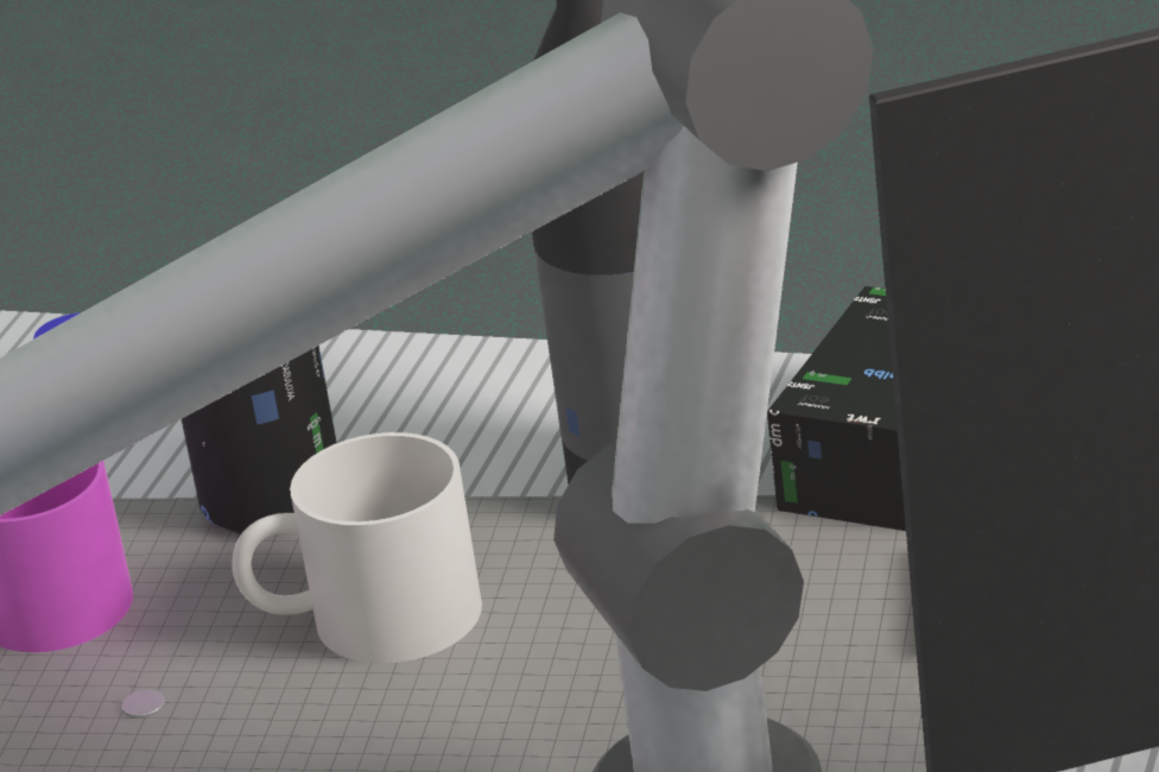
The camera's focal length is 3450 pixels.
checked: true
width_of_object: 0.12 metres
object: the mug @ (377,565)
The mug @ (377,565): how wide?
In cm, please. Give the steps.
Actual size = 12.0 cm, as given
No estimate is needed, so the answer is 12.0 cm.
